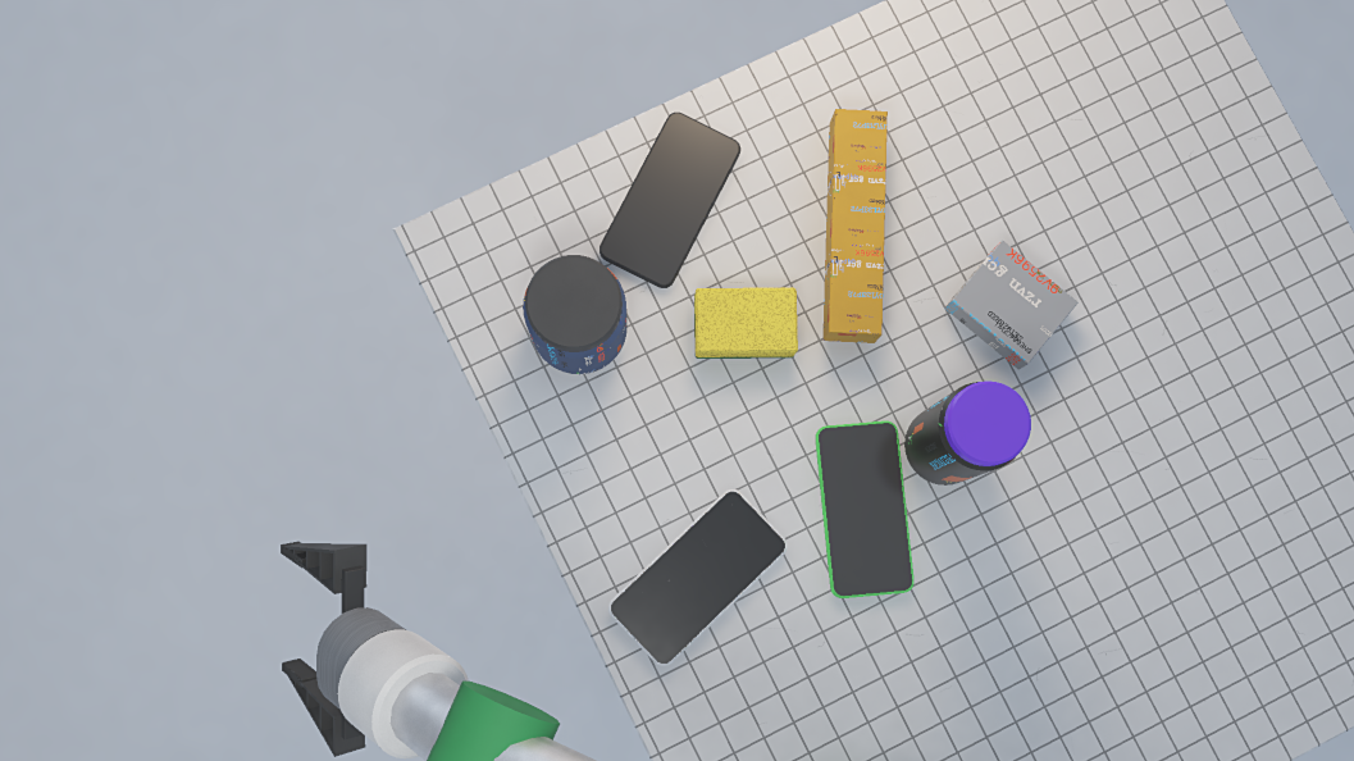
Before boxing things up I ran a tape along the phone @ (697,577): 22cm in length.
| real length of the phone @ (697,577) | 22cm. |
